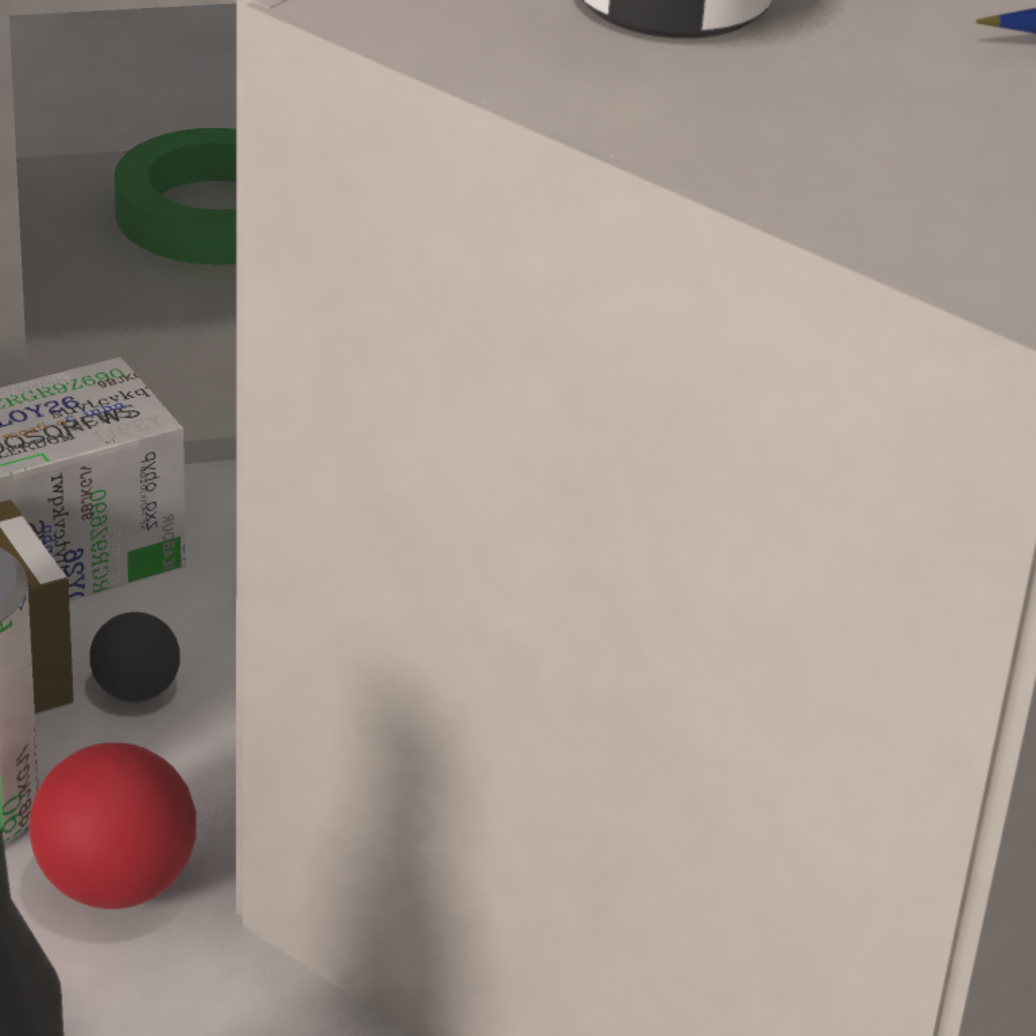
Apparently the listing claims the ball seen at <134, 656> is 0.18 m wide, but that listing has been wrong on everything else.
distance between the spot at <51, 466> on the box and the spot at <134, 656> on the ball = 0.1 m
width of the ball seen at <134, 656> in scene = 0.04 m
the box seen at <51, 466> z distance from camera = 1.24 m
